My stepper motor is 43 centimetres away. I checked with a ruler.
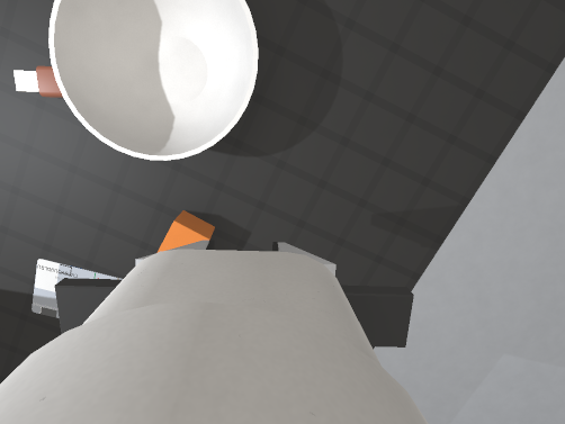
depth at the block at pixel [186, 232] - 22 centimetres
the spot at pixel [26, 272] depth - 25 centimetres
